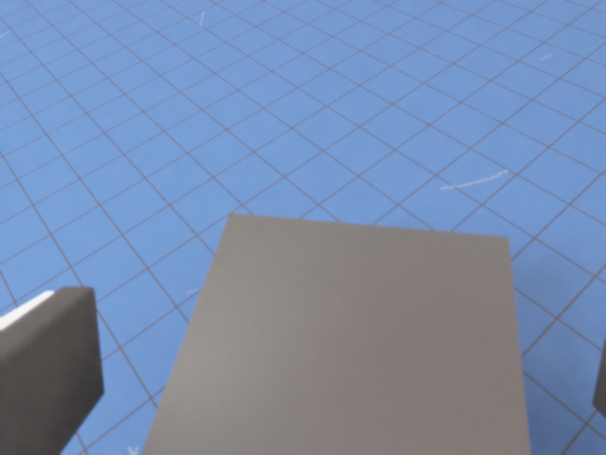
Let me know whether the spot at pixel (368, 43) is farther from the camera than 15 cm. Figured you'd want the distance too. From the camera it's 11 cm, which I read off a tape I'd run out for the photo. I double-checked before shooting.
Nope
